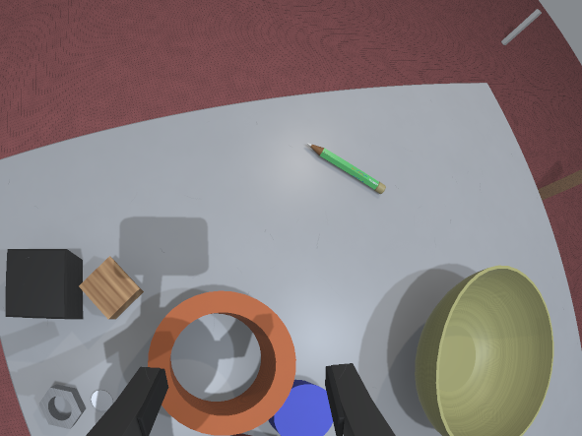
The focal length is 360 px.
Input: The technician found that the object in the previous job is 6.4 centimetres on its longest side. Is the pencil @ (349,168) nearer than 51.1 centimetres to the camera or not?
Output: Yes.
